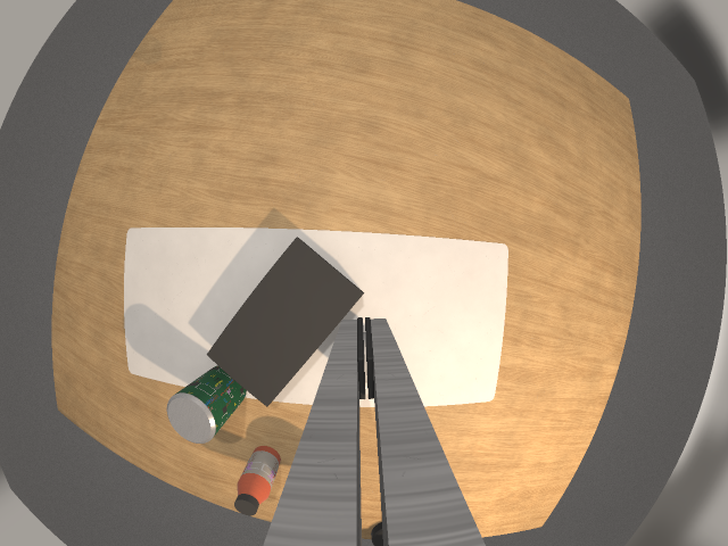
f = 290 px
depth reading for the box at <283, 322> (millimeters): 332
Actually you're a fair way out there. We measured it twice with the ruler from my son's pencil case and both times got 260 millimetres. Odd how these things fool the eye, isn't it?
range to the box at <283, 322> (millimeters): 260
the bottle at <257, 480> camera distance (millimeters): 229
